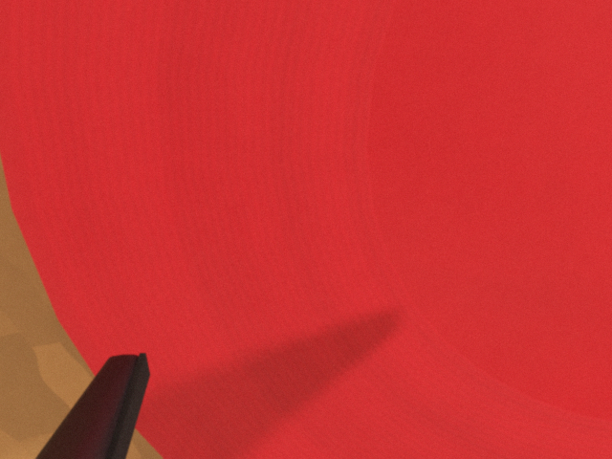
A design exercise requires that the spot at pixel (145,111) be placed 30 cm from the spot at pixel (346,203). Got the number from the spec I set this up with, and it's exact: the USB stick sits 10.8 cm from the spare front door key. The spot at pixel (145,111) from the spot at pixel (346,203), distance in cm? 3.5
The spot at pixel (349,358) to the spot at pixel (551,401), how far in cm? 4.2
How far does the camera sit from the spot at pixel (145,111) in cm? 9.9
